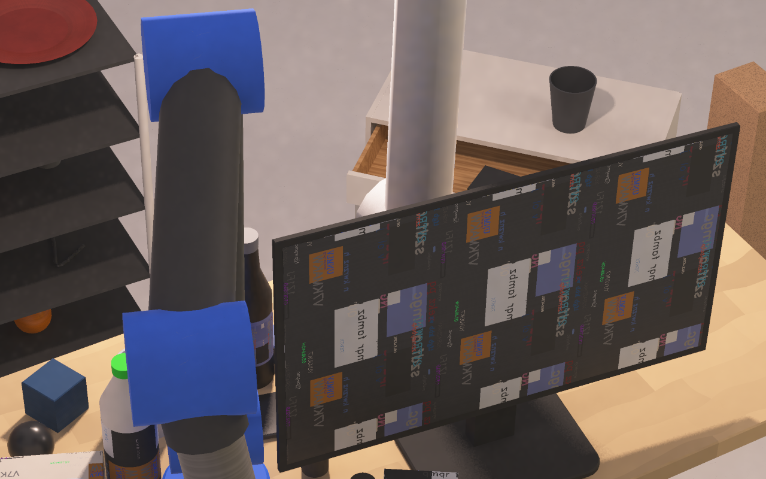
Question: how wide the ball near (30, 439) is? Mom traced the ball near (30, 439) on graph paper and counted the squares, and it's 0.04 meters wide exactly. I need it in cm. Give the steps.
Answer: Actual size ≈ 4.0 cm (as stated)
There's nothing to calculate: the width is 4.0 cm.
